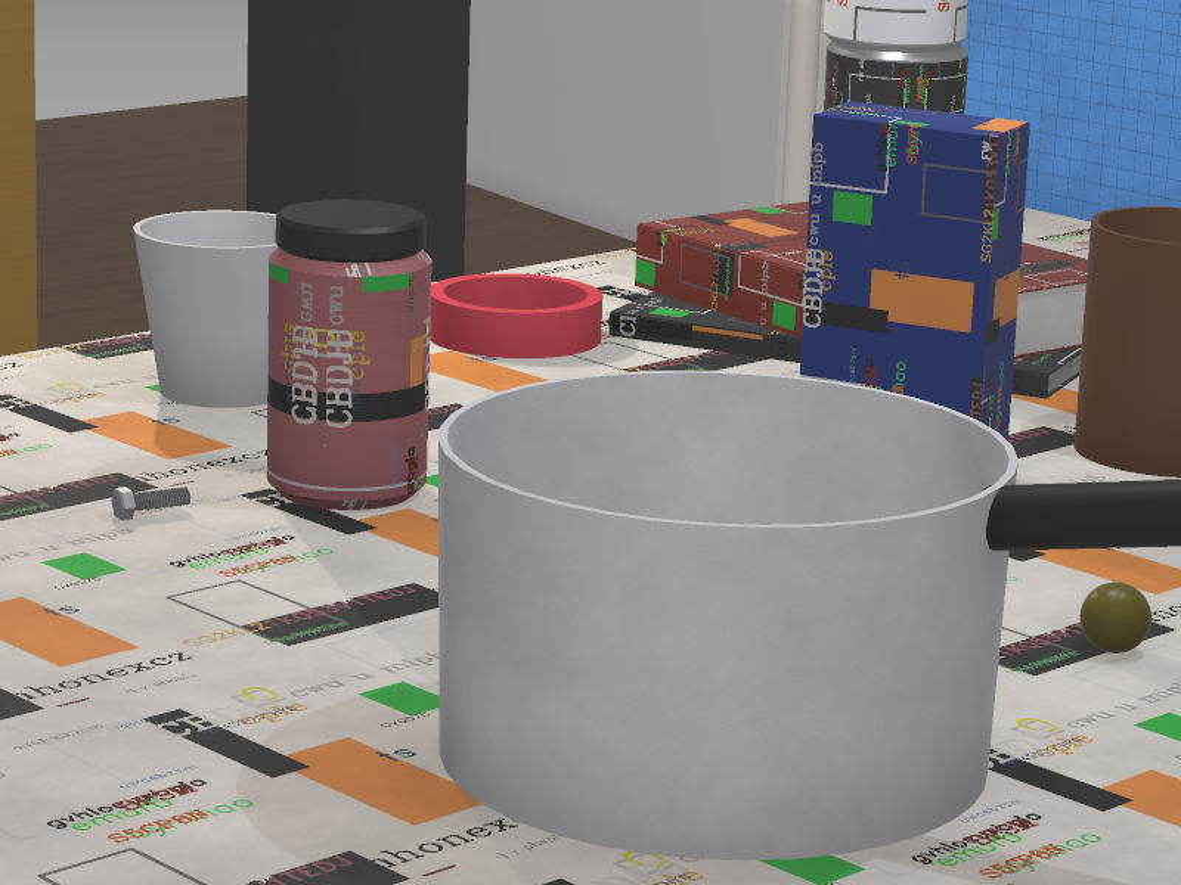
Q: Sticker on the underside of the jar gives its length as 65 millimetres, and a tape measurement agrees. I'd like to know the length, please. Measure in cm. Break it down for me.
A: Physical size: about 6.5 cm (from the question)
Answer: 6.5 cm
